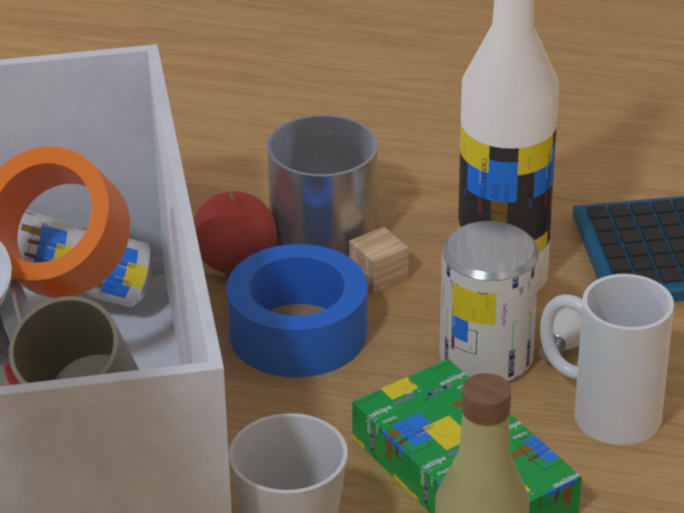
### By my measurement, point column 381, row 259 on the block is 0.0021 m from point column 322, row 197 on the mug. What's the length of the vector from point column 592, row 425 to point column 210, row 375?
0.38 m

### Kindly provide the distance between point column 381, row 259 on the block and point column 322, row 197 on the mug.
It looks closer to 0.07 m, so I'd double-check that 0.0021 m.

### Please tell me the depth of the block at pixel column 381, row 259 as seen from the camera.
1.75 m

